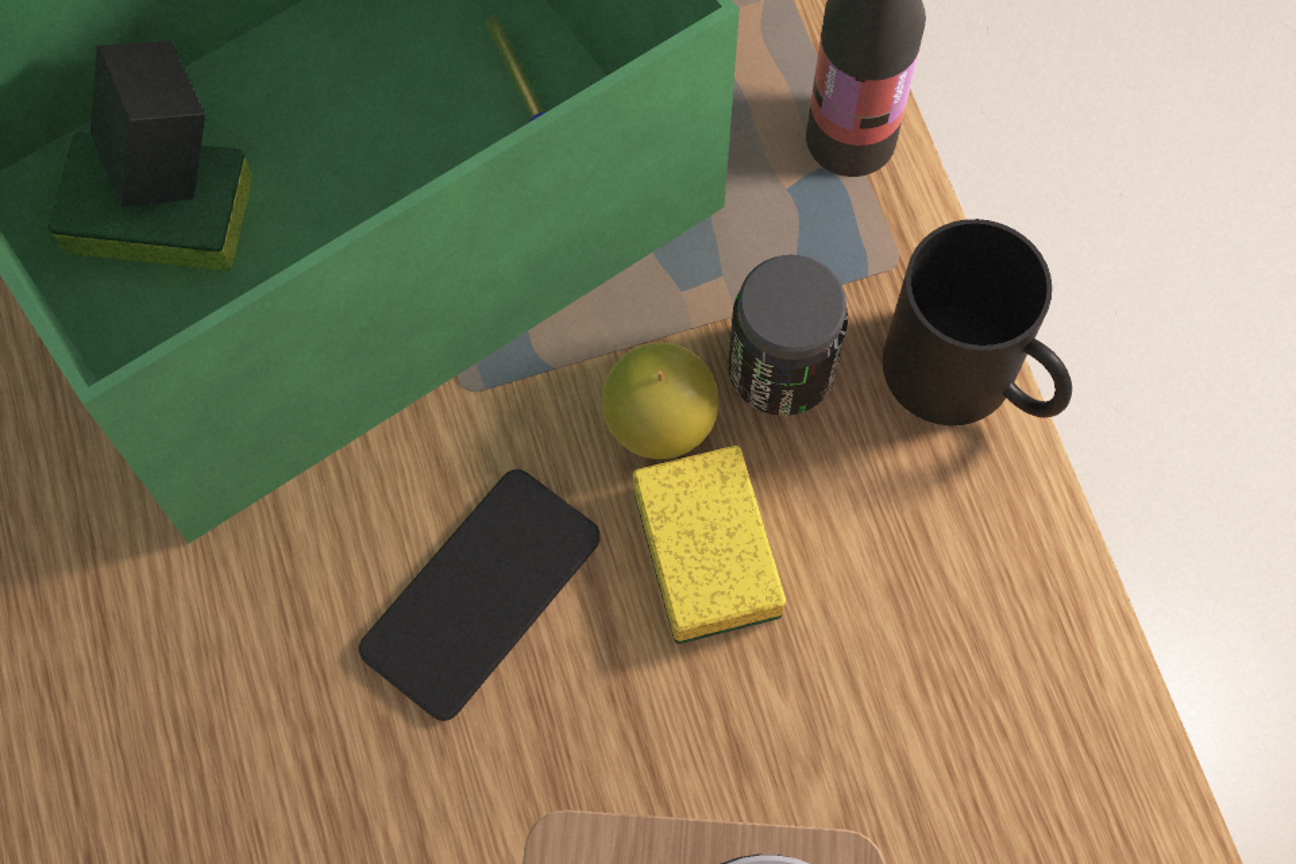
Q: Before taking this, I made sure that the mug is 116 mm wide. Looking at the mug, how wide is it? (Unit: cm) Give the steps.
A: Actual size = 11.6 cm (your figure)
No estimate is needed, so the answer is 11.6 cm.
